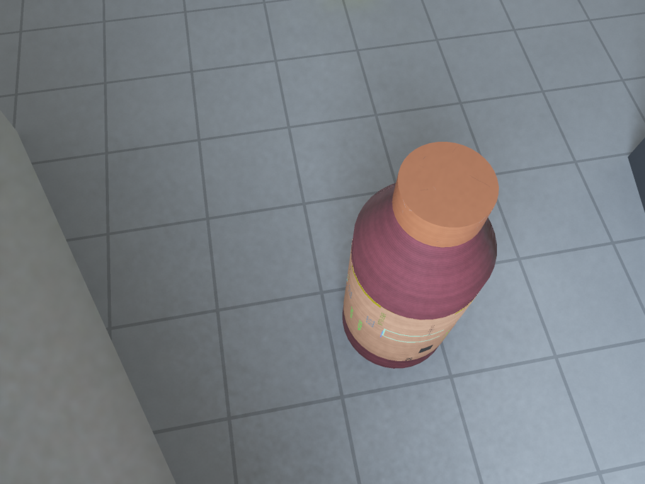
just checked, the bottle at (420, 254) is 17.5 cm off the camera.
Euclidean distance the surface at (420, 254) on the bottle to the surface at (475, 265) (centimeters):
2.1
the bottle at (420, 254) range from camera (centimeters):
17.5
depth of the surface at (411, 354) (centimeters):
24.2
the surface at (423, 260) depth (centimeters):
17.6
